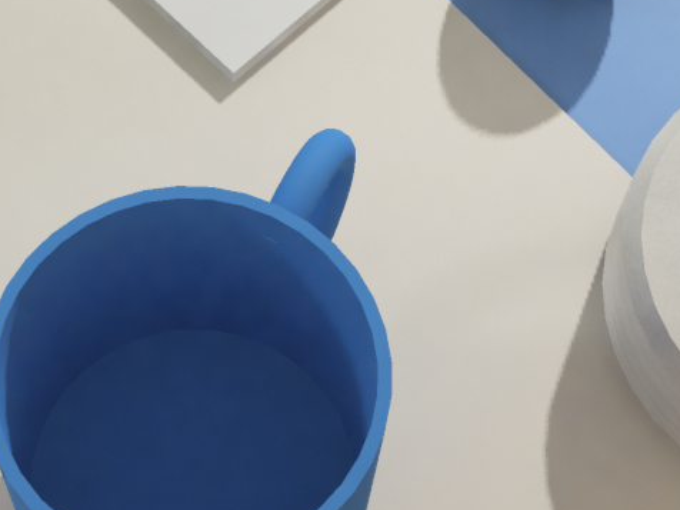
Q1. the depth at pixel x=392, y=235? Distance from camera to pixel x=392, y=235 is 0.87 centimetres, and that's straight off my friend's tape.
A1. I think there's been a mix-up: it looks like 51.2 centimetres, not 0.87 centimetres.

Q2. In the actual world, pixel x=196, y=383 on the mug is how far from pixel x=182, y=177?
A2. About 5.9 centimetres.

